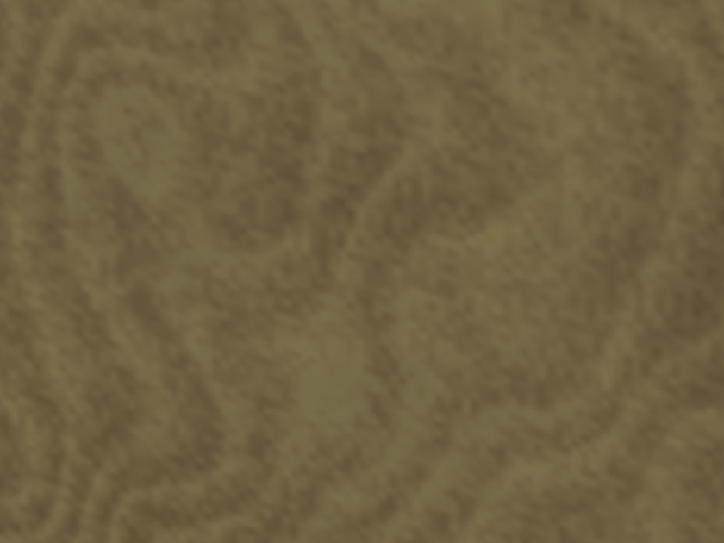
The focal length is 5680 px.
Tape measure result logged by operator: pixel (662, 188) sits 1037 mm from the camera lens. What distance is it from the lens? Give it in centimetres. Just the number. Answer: 103.7
